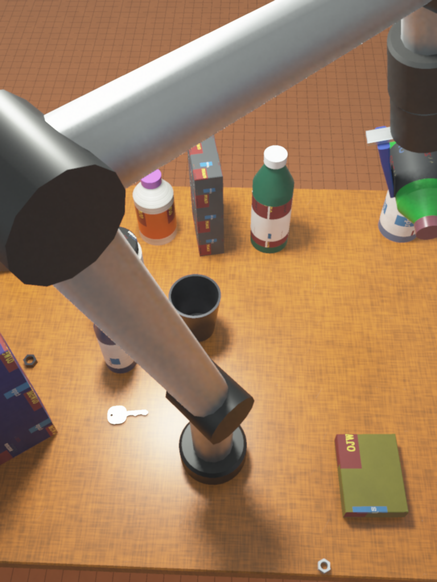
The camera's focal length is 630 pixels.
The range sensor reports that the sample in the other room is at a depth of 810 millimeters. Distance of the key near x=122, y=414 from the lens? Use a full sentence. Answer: The key near x=122, y=414 sits 803 millimeters from the camera.
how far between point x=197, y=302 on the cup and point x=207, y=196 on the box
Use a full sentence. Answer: The direct distance between point x=197, y=302 on the cup and point x=207, y=196 on the box works out to 146 millimeters.
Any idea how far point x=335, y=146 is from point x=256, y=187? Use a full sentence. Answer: Measured in 3D, the distance from point x=335, y=146 to point x=256, y=187 is 1169 millimeters.
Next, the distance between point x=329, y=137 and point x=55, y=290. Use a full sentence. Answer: Between point x=329, y=137 and point x=55, y=290, the distance is 1289 millimeters.
